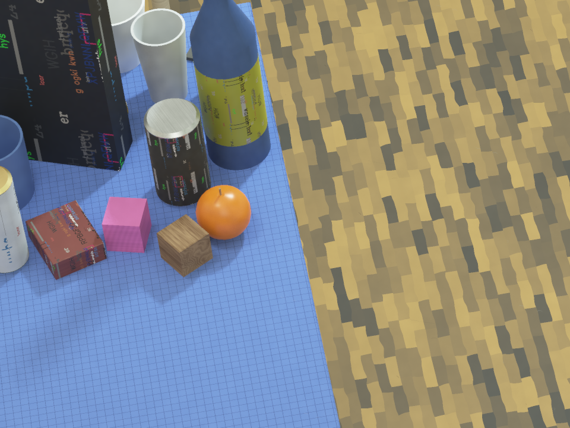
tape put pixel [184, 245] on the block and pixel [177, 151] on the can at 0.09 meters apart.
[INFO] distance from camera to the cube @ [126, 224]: 2.78 meters
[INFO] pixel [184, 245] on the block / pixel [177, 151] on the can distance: 0.09 meters
